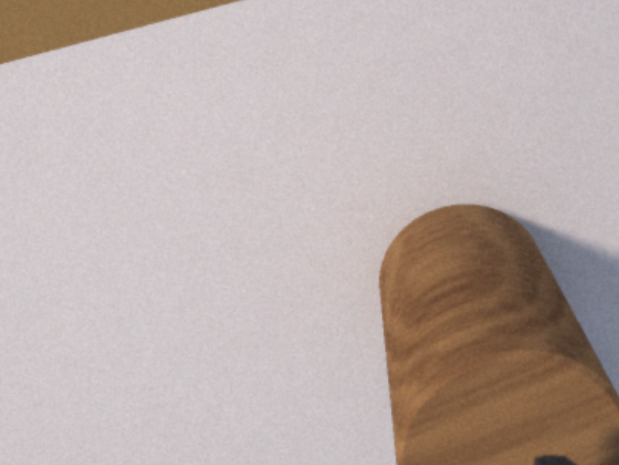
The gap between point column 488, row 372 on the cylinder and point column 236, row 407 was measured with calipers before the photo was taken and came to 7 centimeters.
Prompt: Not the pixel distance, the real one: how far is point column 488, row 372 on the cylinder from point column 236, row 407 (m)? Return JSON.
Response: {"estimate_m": 0.07}

